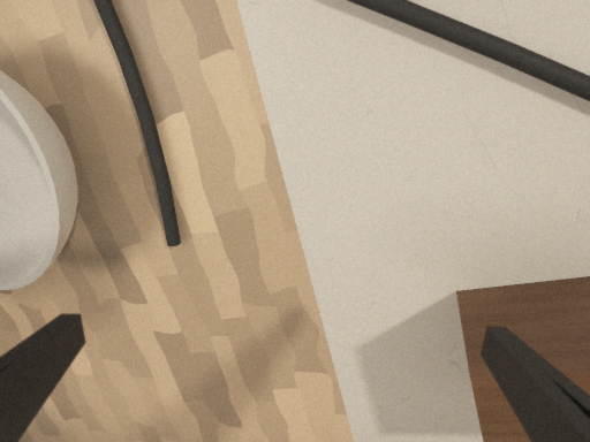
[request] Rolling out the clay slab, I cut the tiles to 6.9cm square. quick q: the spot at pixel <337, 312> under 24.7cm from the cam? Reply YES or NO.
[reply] YES
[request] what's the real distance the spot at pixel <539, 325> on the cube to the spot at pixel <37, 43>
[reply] About 21cm.
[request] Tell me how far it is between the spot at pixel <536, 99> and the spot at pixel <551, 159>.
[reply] They're about 2cm apart.
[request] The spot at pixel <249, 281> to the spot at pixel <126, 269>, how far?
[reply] They're about 6.4cm apart.
